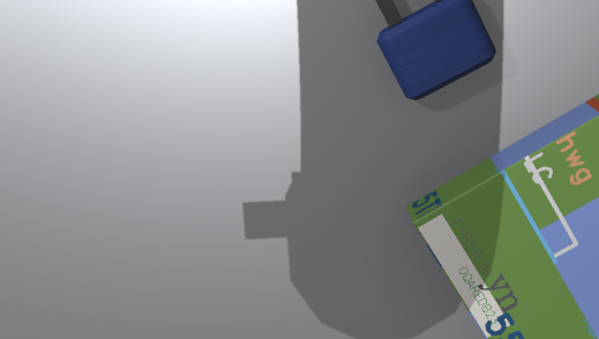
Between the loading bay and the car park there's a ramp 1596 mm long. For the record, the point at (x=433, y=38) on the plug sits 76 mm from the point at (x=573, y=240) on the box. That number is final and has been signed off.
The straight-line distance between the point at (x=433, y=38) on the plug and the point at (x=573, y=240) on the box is 76 mm.
